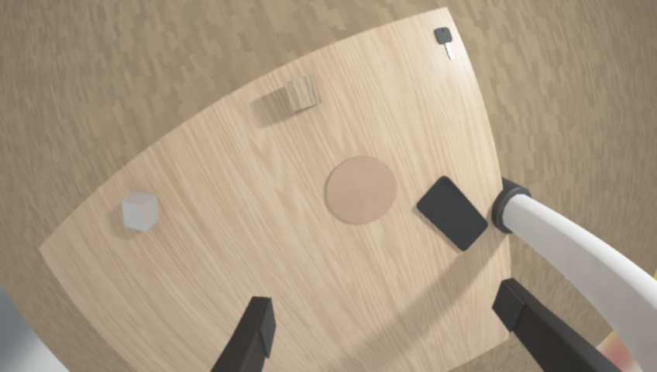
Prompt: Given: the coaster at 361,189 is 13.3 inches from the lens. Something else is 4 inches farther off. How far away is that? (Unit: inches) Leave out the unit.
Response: 17.3

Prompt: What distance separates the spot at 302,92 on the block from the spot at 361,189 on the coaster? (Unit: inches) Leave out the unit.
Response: 5.6

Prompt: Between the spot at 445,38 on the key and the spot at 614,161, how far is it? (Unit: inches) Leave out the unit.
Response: 72.2

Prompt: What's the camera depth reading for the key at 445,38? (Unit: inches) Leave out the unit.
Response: 11.1

